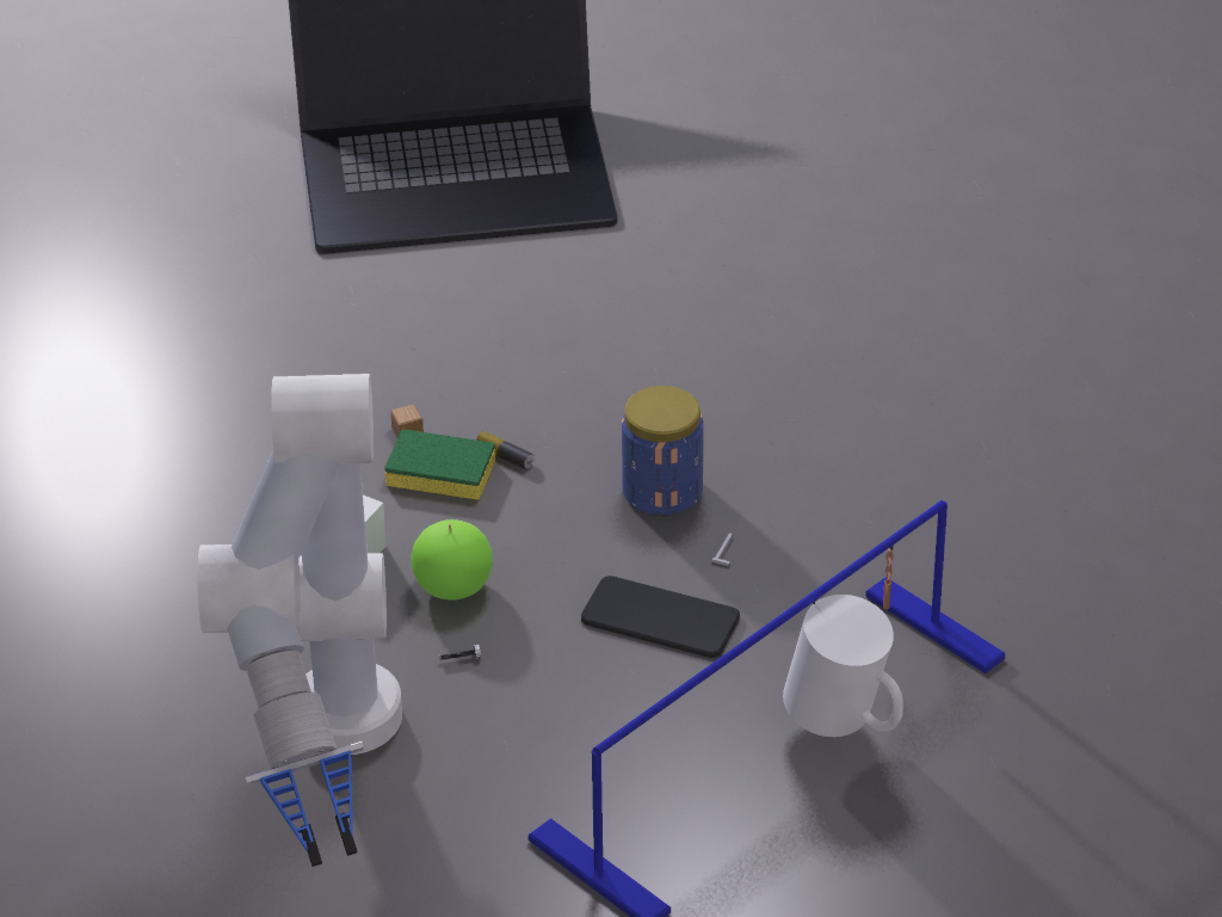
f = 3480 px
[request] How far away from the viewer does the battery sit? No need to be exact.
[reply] The camera is 3.7 m from the battery.
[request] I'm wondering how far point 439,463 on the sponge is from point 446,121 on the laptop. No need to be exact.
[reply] I'd say 0.6 m.
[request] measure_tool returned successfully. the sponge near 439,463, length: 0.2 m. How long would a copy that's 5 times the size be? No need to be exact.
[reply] That comes to 1 m.
